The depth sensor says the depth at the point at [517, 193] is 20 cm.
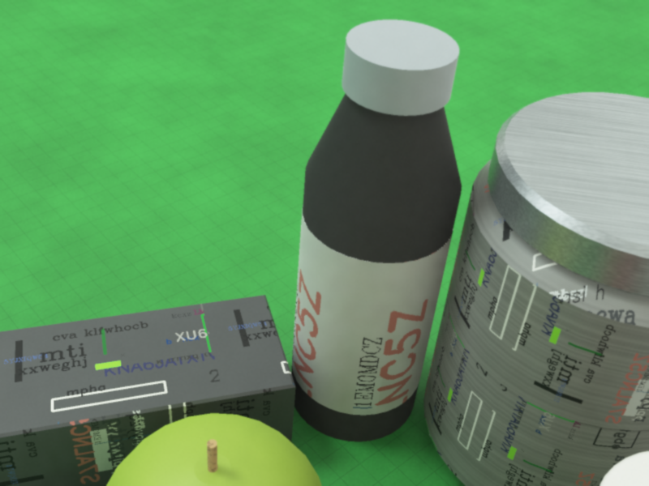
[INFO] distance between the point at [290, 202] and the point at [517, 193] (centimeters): 19
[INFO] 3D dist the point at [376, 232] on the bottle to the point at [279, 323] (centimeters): 11
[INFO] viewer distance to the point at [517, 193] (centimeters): 20
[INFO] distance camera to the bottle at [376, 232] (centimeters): 21.6
